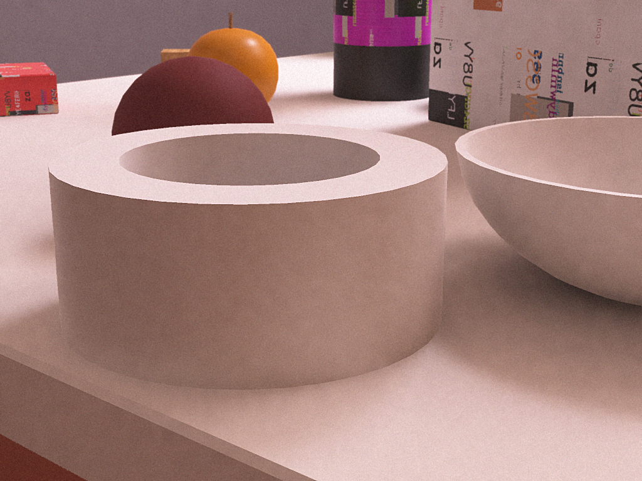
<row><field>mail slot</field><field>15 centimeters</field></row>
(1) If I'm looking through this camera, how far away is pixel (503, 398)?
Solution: 24 centimeters or so.
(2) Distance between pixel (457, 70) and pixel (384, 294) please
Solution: Just about 38 centimeters.
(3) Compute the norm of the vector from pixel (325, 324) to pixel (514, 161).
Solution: Roughly 15 centimeters in a straight line.
